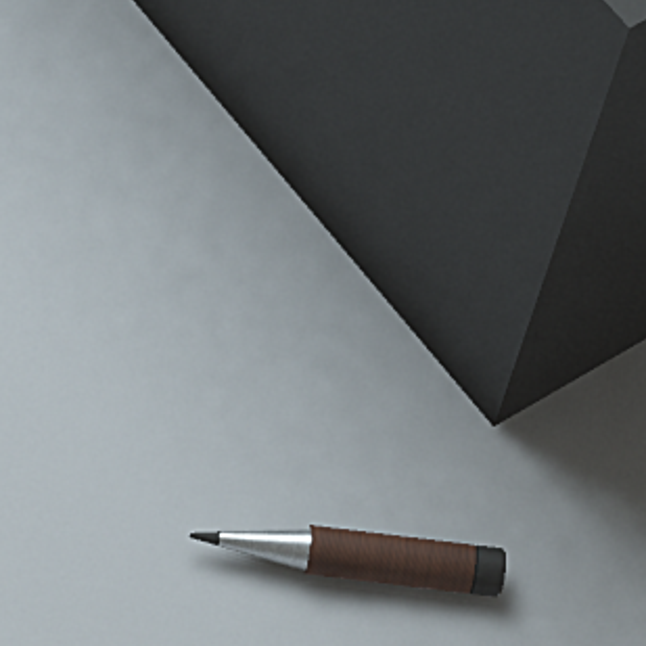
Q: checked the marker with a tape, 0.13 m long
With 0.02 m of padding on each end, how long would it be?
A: 0.17 m
